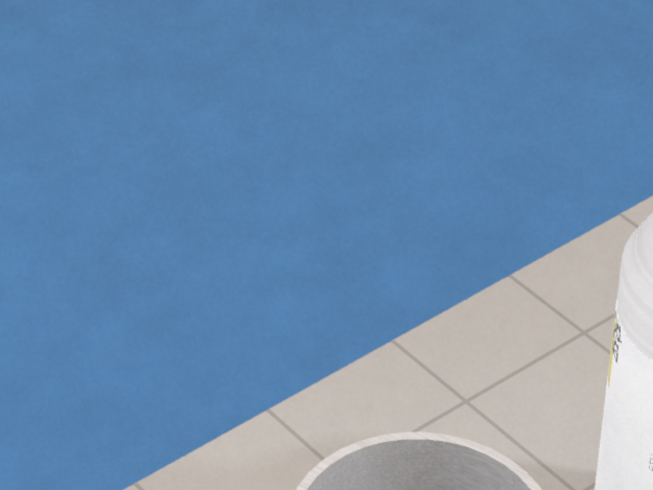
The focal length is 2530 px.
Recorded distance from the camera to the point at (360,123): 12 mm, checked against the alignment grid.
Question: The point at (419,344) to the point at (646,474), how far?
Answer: 154 mm

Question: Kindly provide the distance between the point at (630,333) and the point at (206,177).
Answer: 1229 mm

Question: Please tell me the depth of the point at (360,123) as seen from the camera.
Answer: Roughly 2036 mm. The 12 mm figure must have the wrong number or unit.

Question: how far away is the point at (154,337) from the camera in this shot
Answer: 1841 mm

